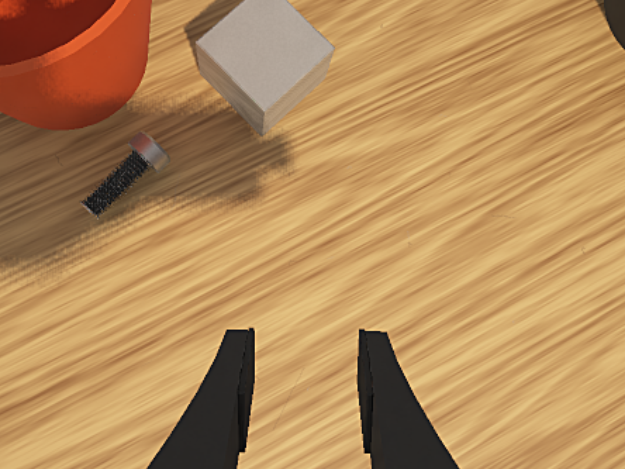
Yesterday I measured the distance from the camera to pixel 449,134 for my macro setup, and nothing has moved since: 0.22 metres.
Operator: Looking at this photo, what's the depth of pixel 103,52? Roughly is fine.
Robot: ~0.15 metres
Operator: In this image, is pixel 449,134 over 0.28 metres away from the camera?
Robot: no
